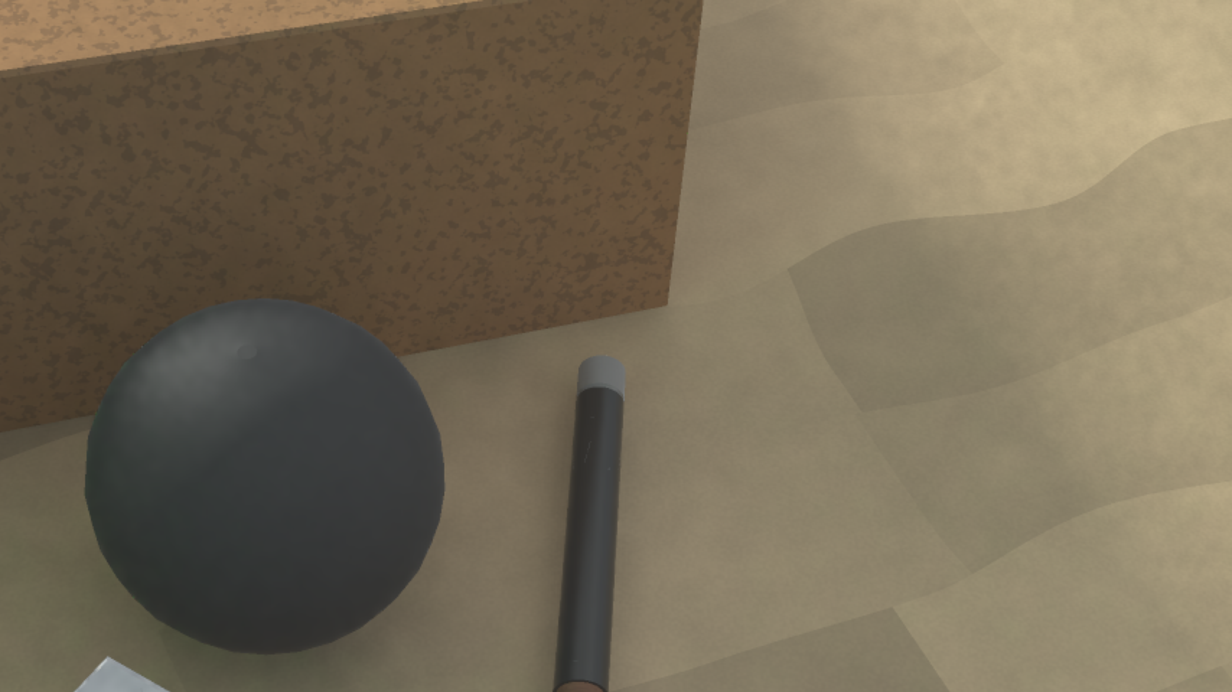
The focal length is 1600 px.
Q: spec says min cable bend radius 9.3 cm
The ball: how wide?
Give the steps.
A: Depth ≈ 24.4 cm
Edge pixels: (85, 476), (443, 476)
Span in the image = 443 − 85 = 358 px
Physical span = depth × span in the image / focal length = 24.4 × 358 / 1600 = 5.5 cm
